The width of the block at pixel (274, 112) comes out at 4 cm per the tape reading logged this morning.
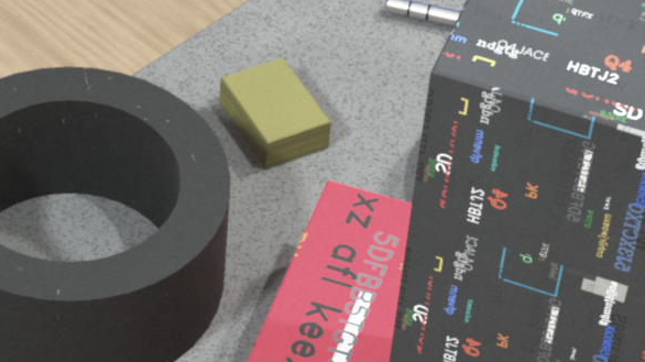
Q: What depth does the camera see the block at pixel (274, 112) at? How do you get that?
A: Physical span ≈ 4.0 cm (given)
Edge pixels: (242, 135), (306, 90)
Span in the image = √((306 - 242)² + (135 - 90)²) = 78 px
Focal length ≈ 2530 px
Depth = focal length × physical span / span in the image = 2530 × 4.0 / 78 = 129.7 cm
